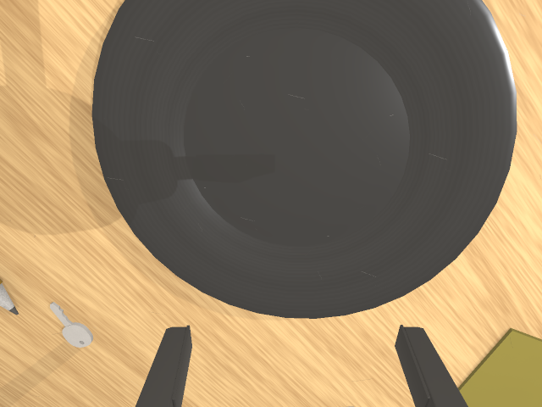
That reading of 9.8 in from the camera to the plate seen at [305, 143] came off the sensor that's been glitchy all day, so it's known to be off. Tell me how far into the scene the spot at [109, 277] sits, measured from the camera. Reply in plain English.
The depth is 11.4 in.
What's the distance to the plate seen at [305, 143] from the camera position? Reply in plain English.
The plate seen at [305, 143] sits about 8.8 in away.
